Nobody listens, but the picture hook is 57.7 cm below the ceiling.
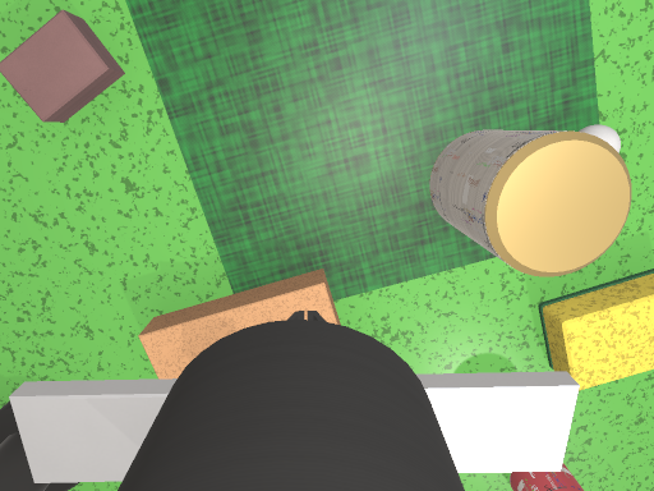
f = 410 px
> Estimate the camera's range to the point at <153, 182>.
30.2 cm
